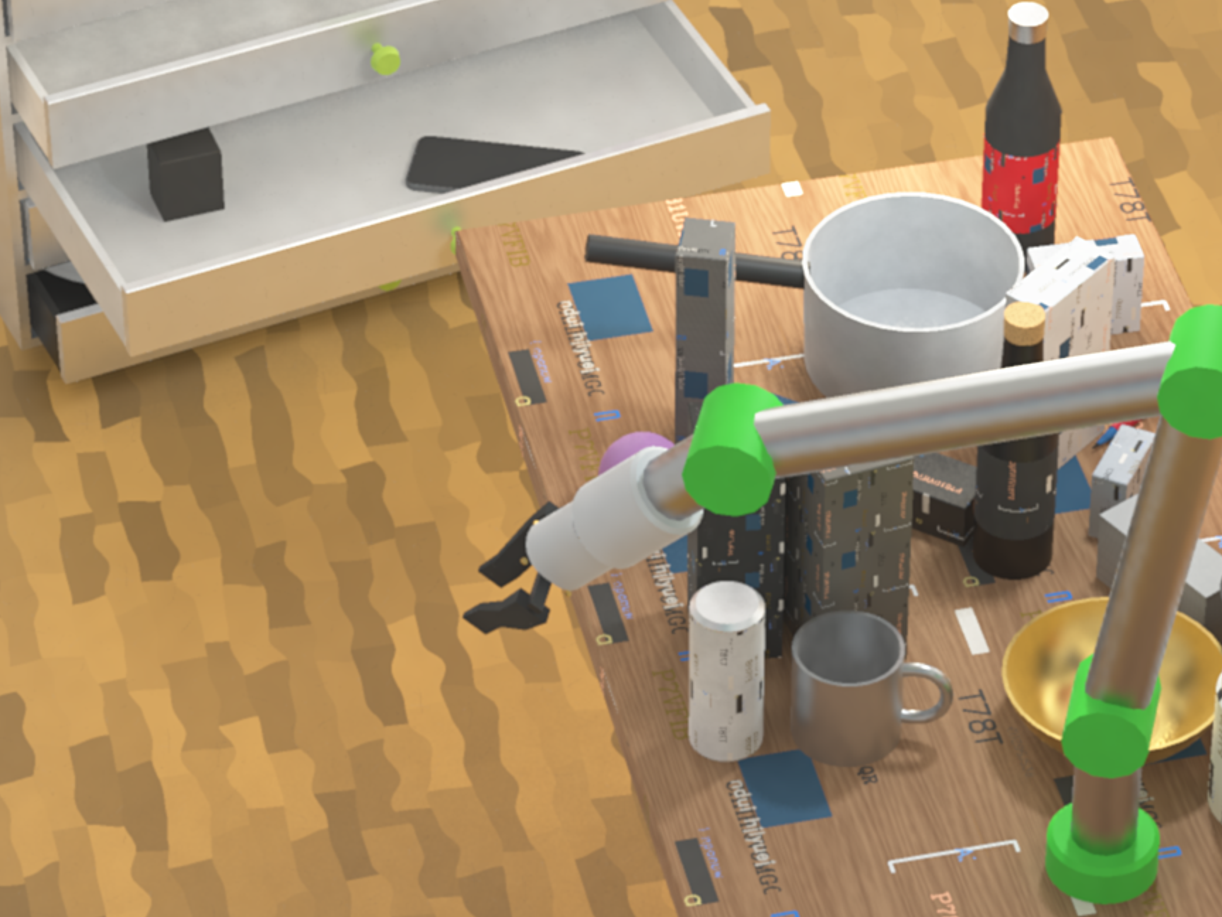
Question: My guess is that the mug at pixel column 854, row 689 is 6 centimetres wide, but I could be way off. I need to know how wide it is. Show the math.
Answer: Distance ≈ 437.0 cm
Endpoints: (792, 688), (952, 688)
Size in pixels = 952 - 792 = 160 px
Focal length ≈ 6100 px
True size = distance · size in pixels / focal length = 437.0 · 160 / 6100 = 11.5 cm
